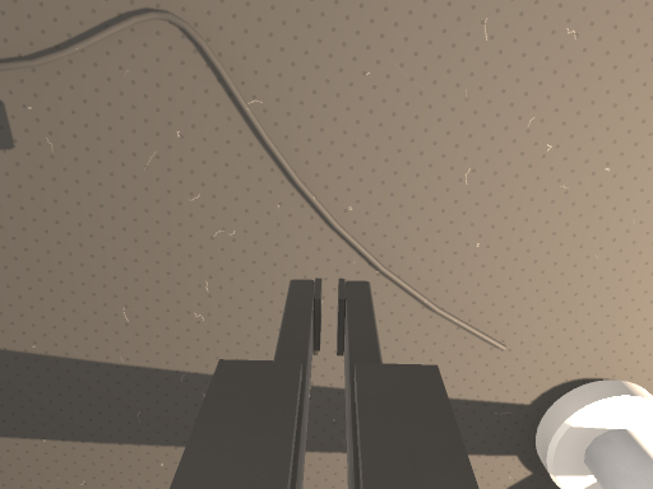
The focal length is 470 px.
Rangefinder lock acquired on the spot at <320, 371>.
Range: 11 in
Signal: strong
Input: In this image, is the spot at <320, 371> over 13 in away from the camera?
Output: No.
